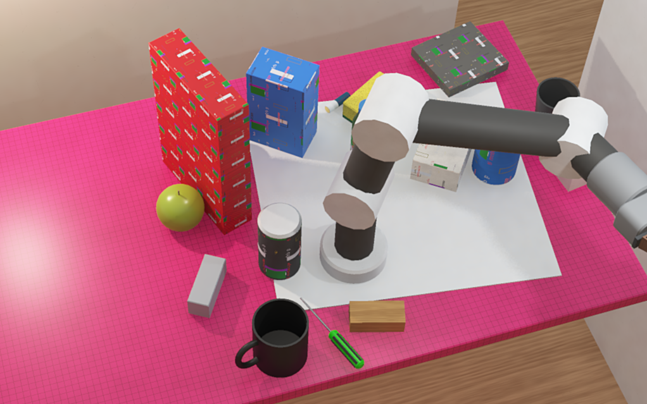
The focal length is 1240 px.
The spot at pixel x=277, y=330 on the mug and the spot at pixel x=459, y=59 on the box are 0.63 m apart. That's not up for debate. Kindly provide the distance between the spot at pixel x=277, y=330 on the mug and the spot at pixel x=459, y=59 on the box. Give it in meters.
0.63 m.

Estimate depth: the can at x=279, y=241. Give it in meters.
1.84 m.

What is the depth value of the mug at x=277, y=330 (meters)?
1.88 m.

